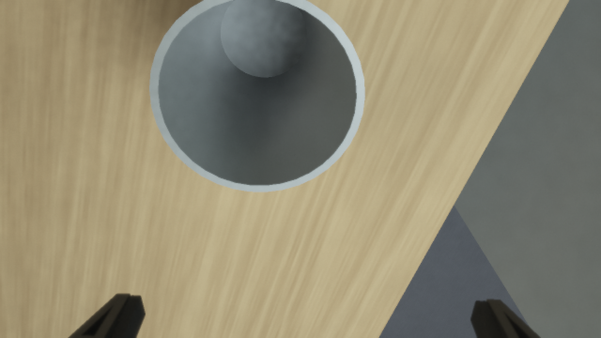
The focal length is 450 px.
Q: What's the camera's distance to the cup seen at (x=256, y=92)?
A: about 246 mm
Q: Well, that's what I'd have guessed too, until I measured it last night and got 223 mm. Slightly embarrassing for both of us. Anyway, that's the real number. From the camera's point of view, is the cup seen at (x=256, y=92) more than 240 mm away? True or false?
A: false
